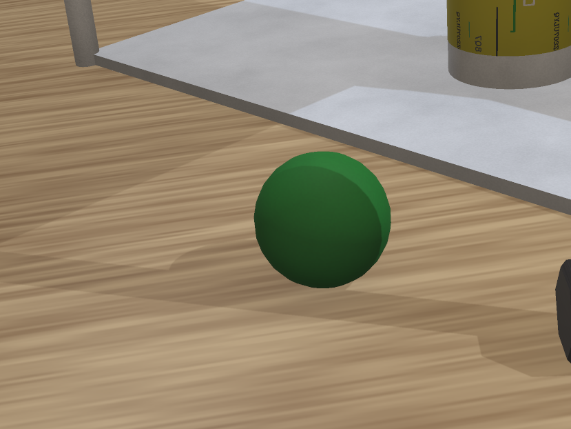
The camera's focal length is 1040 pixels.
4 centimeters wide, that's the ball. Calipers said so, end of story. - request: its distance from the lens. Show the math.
Real size ≈ 4.0 cm (your figure)
Opposite edges: (271, 175), (373, 263)
Size in the image = √((373 − 271)² + (263 − 175)²) = 135 px
Distance = focal length × real size ÷ size in the image = 1040 × 4.0 ÷ 135 = 30.8 cm
